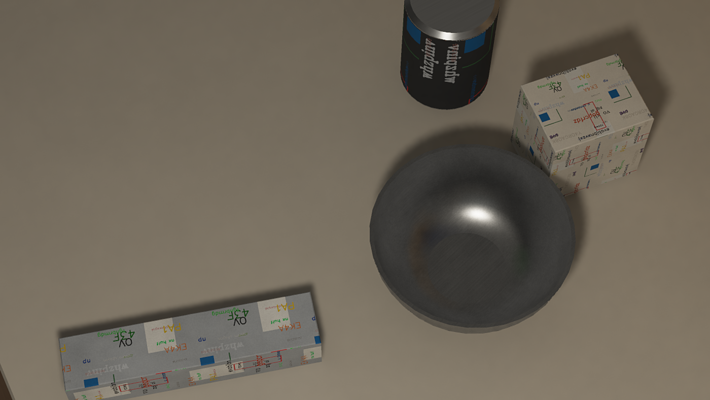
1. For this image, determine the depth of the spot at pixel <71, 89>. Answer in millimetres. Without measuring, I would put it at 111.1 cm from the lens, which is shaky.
1284 mm
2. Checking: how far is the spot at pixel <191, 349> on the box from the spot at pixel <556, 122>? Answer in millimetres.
324 mm
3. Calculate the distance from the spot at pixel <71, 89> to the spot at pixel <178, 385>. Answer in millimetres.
285 mm
